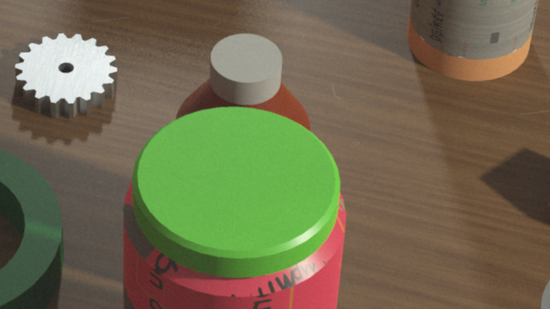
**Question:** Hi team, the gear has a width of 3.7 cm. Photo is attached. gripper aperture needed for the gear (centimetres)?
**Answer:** 3.7 cm

